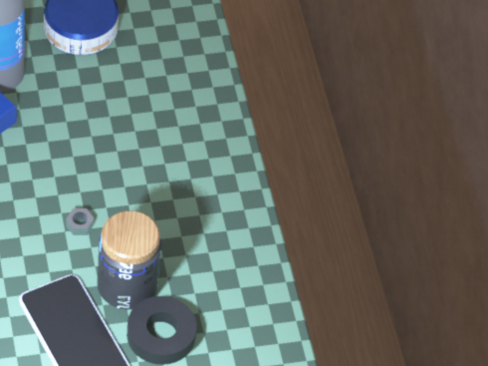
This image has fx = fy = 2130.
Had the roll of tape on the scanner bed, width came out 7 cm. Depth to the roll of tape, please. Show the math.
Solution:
Physical span ≈ 7.0 cm (from the question)
Edge pixels: (126, 330), (195, 330)
Apparent span = 195 - 126 = 69 px
Distance = focal length * physical span / apparent span = 2130 * 7.0 / 69 = 216.1 cm
